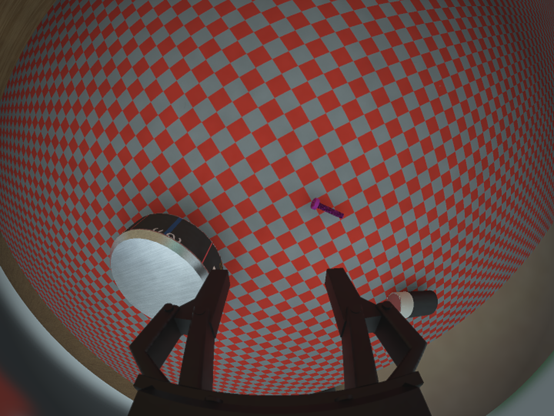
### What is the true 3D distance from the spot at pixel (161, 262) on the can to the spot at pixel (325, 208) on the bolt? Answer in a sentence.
It comes to 4.3 in.

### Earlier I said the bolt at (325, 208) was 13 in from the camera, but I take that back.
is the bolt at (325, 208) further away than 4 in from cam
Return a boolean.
True

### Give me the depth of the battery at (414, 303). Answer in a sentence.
That's 6 in.

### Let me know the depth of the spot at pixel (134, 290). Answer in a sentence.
It's about 4.9 in away.

